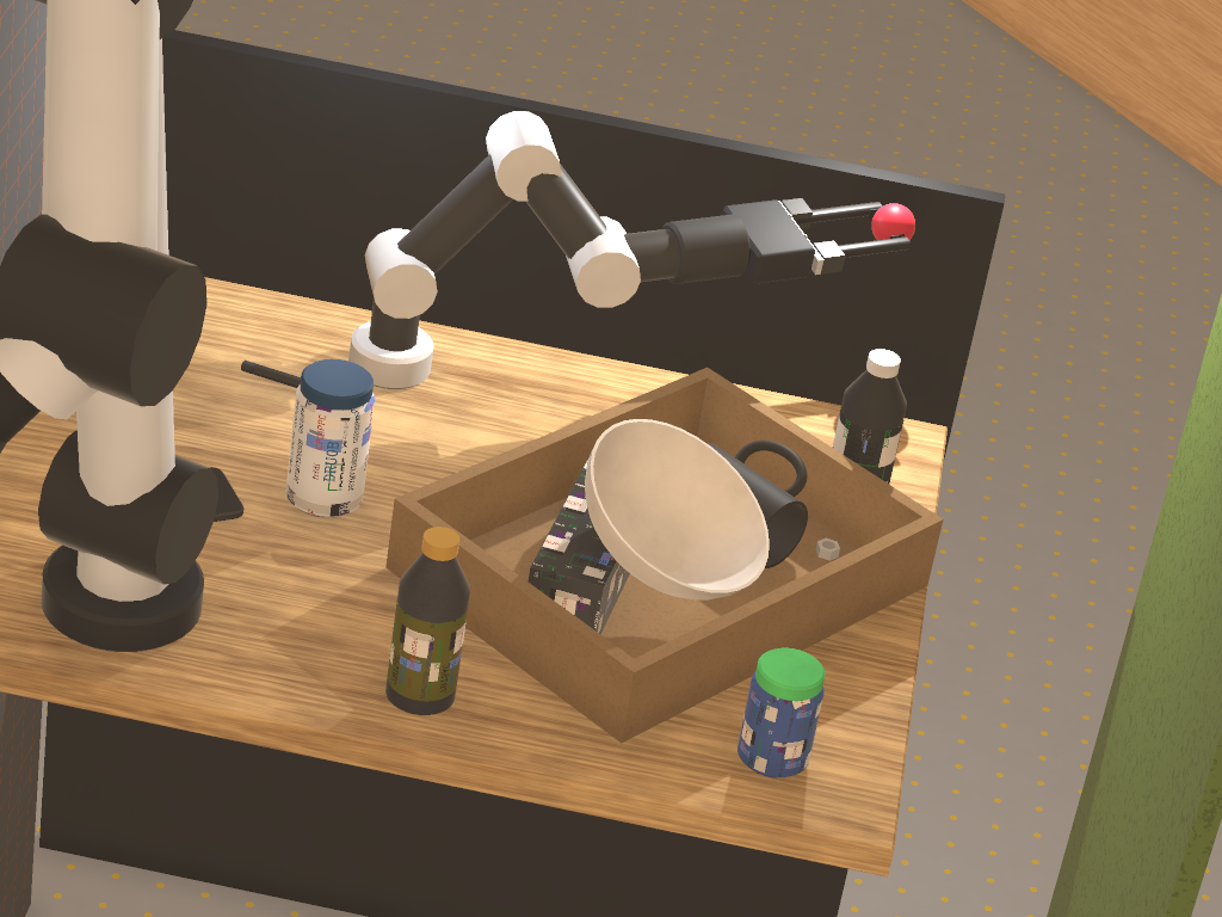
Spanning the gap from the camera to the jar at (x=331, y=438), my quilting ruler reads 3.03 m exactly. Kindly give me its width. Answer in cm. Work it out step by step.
Depth ≈ 303.0 cm (as stated)
Edge pixels: (292, 434), (369, 442)
Size in pixels = √((369 − 292)² + (442 − 434)²) = 77 px
Focal length ≈ 3310 px
Real size = depth × size in pixels / focal length = 303.0 × 77 / 3310 = 7.0 cm
